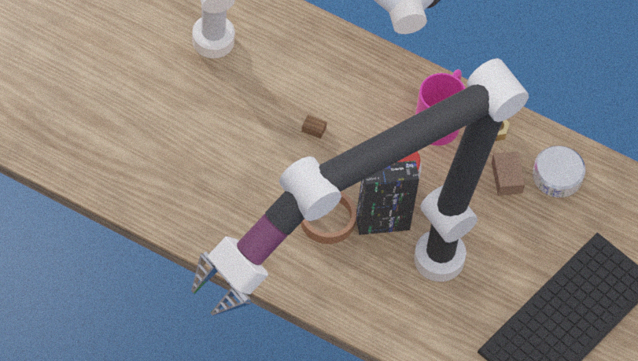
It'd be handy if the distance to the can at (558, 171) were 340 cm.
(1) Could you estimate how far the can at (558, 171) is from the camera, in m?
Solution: 3.86
